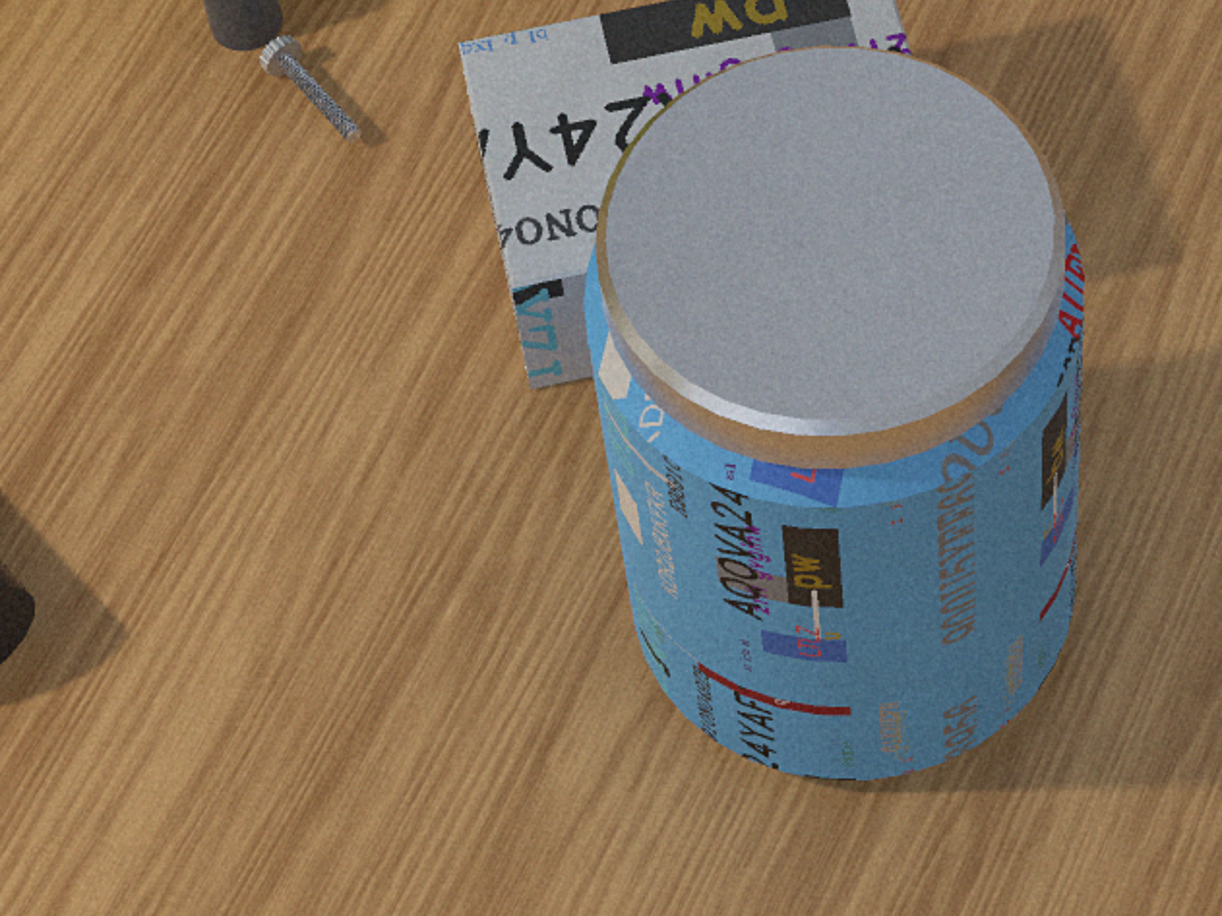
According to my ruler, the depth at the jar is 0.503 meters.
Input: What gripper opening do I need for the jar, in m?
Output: 0.065 meters
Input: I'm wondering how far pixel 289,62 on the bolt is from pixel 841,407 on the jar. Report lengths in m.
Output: 0.186 meters
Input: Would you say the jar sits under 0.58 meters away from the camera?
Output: Yes
